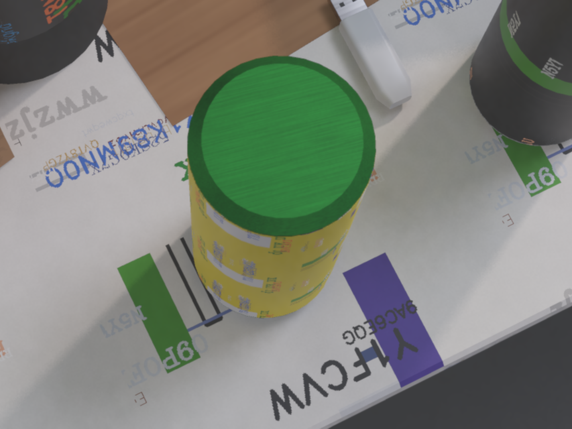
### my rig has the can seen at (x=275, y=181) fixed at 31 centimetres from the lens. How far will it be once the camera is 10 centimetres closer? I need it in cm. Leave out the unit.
21

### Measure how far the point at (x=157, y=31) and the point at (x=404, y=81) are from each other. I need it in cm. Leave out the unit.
8.5

